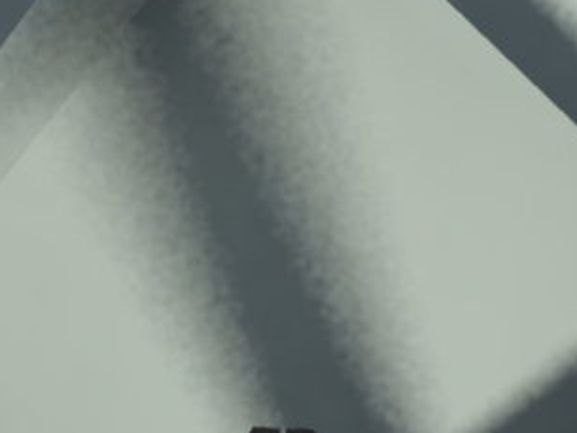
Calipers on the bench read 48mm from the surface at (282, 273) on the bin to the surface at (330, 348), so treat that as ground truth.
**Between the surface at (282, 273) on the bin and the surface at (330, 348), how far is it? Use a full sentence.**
Measured in 3D, the distance from the surface at (282, 273) on the bin to the surface at (330, 348) is 48mm.

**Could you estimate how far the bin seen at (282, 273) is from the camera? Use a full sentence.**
The z-distance from the camera to the bin seen at (282, 273) is 389mm.

